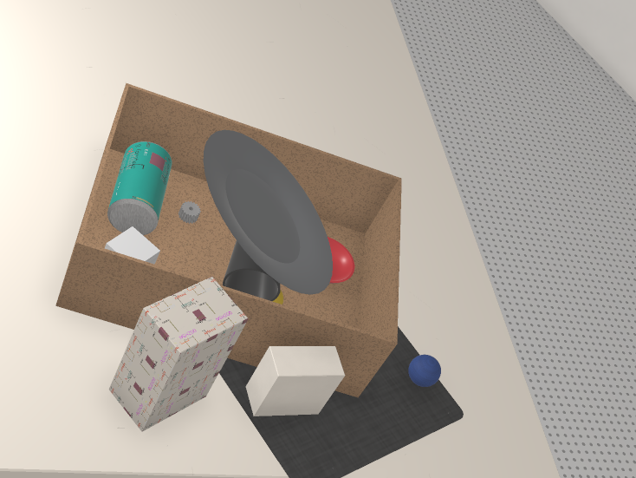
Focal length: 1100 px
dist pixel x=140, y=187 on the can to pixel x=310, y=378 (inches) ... 13.4
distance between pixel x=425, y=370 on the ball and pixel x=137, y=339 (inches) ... 16.4
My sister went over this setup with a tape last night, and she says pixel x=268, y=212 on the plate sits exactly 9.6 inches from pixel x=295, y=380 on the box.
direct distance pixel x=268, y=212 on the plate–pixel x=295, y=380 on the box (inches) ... 9.6
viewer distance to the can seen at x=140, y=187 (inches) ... 55.6
